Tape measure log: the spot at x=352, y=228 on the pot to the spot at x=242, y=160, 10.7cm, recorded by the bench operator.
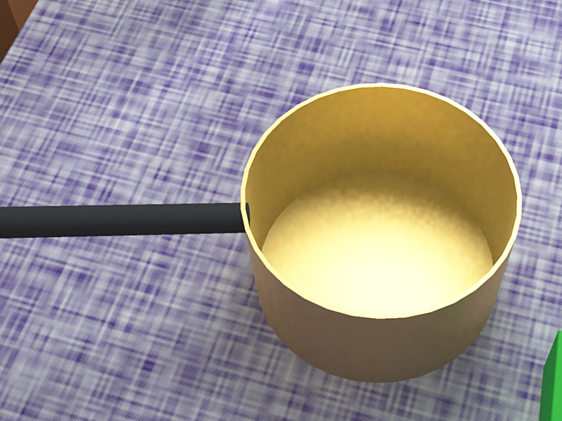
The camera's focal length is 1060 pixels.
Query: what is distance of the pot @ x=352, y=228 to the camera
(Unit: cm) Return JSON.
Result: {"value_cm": 78.6}
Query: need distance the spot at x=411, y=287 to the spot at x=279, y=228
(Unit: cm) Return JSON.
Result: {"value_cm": 10.9}
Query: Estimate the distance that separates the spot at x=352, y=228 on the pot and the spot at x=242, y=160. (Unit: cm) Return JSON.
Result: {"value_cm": 10.7}
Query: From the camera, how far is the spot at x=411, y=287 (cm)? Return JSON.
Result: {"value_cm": 75.7}
